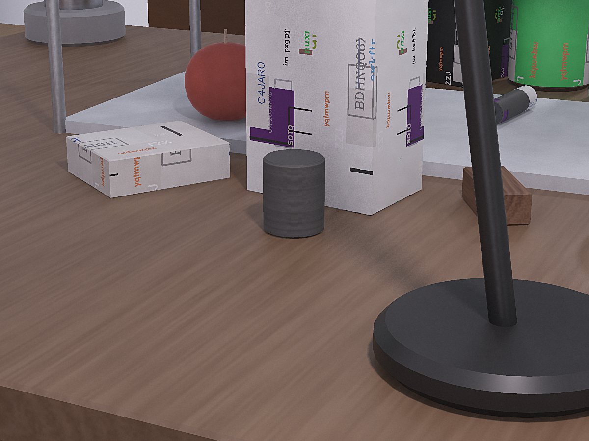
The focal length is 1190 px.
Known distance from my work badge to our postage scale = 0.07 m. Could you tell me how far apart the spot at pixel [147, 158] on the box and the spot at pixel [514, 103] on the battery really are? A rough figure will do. roughly 0.3 m
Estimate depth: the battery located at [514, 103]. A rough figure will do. The camera is 0.89 m from the battery located at [514, 103].
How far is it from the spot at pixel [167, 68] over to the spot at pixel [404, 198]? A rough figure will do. It's about 0.45 m.
